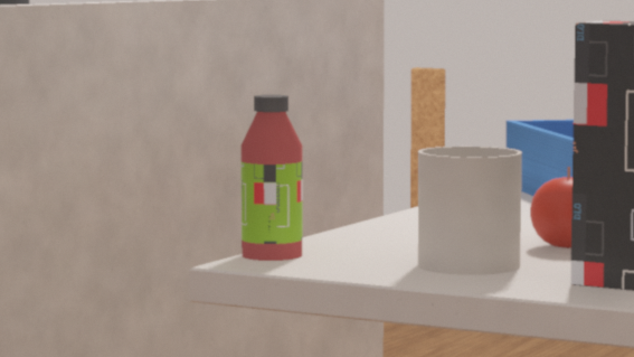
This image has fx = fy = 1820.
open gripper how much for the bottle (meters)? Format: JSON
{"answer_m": 0.05}
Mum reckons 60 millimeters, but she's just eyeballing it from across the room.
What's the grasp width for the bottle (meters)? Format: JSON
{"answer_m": 0.05}
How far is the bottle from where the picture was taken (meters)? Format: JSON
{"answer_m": 1.57}
